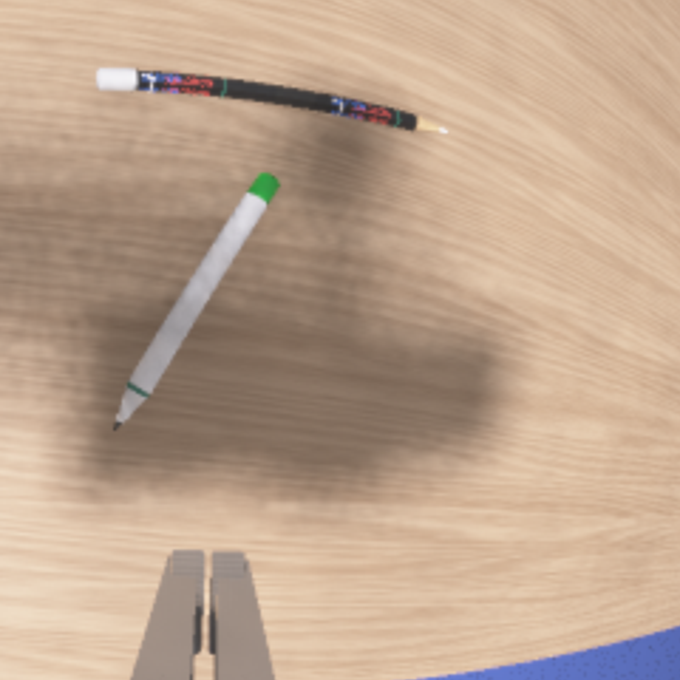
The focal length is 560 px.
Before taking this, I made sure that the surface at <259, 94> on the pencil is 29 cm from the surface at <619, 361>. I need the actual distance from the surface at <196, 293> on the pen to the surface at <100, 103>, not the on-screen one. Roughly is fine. 9 cm
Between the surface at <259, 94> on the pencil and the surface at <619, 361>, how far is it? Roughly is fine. 29 cm
